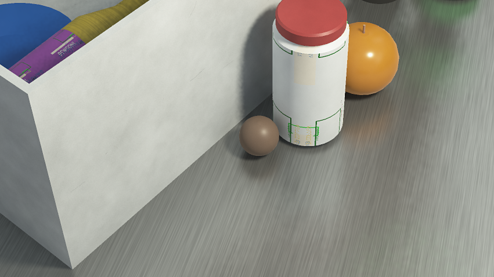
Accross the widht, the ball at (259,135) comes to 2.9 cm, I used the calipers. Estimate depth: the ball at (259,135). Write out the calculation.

Physical span = 2.9 cm (as stated)
Edges: (239, 135), (278, 135)
Span in pixels = 278 - 239 = 39 px
Focal length: about 910 px
Distance = focal length * physical span / span in pixels = 910 * 2.9 / 39 = 67.7 cm
